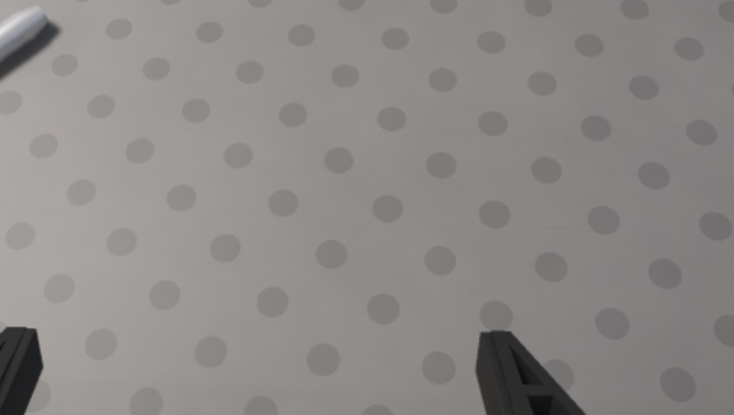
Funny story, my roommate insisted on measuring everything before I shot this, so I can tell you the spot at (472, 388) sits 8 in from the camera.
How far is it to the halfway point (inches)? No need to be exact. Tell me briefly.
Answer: That comes to 4 in.
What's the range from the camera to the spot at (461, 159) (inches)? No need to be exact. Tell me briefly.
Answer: The depth at the spot at (461, 159) is 9 in.
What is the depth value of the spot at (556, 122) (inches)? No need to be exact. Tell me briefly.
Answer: The spot at (556, 122) is at a depth of 9 in.
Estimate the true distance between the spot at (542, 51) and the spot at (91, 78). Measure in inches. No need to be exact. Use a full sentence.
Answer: Measured in 3D, the distance from the spot at (542, 51) to the spot at (91, 78) is 5 in.
